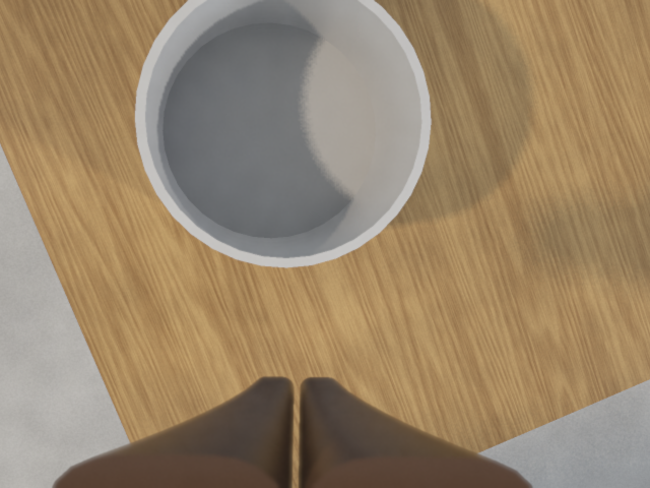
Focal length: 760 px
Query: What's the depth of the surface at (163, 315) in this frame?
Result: Its depth is about 30.9 centimeters.
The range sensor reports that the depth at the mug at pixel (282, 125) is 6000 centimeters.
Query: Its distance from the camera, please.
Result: 6000 centimeters can't be right. It looks like about 30.5 centimeters.
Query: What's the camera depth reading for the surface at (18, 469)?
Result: About 30.7 centimeters from the camera.
